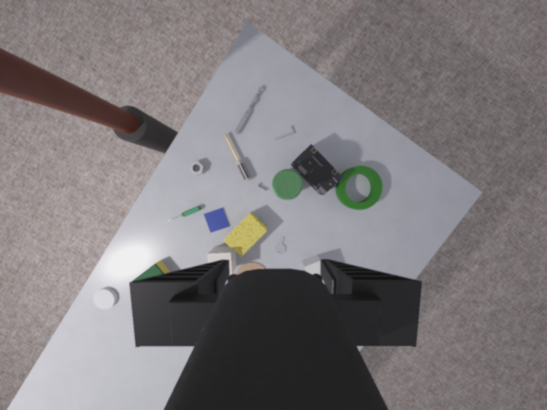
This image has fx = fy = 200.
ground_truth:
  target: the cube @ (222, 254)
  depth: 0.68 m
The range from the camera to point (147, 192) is 0.74 m.
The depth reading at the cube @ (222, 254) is 0.68 m.
